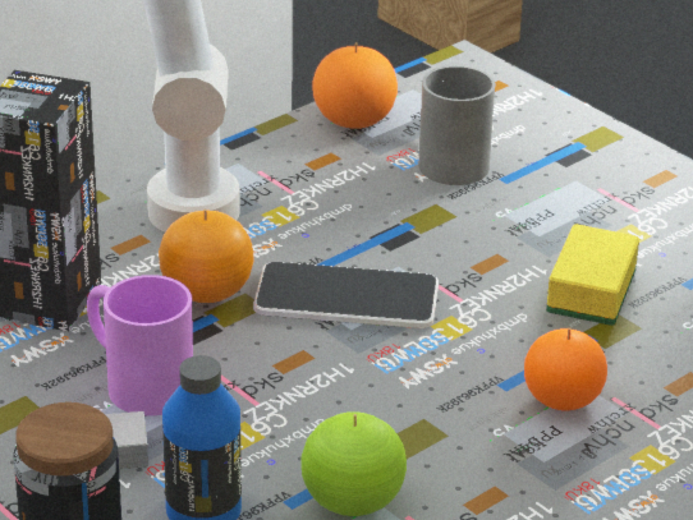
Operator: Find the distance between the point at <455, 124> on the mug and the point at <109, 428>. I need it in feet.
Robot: 2
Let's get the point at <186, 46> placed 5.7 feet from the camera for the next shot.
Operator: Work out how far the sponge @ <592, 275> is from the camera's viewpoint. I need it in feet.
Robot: 5.8
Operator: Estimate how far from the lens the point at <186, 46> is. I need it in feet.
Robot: 5.9
